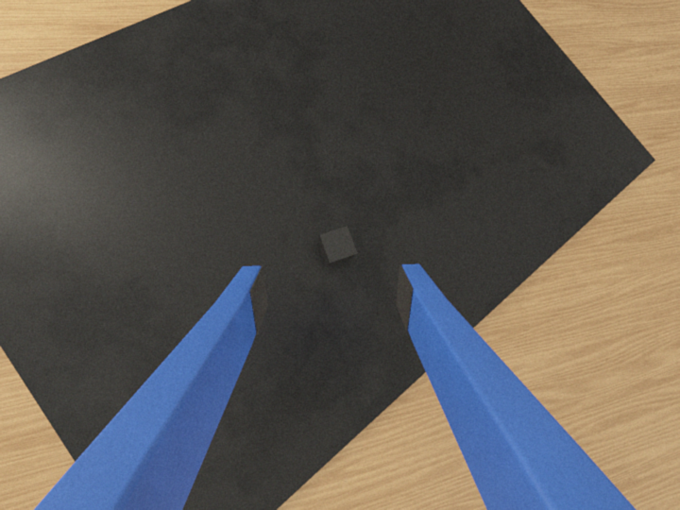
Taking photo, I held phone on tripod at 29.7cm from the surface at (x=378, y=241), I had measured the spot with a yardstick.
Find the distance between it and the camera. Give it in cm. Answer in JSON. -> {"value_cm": 29.7}
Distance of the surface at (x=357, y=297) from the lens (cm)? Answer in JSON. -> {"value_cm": 28.3}
